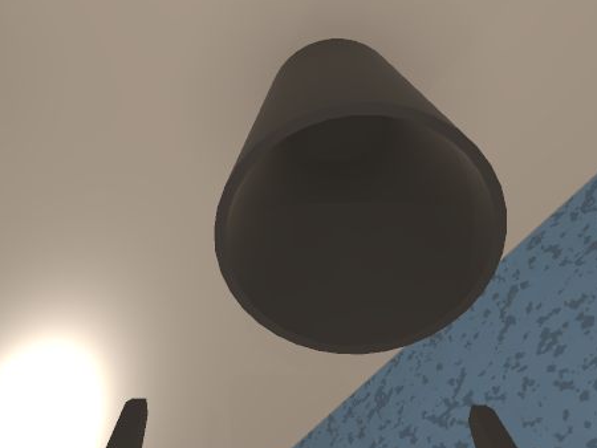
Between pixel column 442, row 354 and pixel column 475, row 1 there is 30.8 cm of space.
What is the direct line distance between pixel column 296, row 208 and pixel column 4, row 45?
10.6 cm
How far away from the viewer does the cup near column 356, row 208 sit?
19.8 cm
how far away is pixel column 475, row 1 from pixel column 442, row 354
30.8 cm
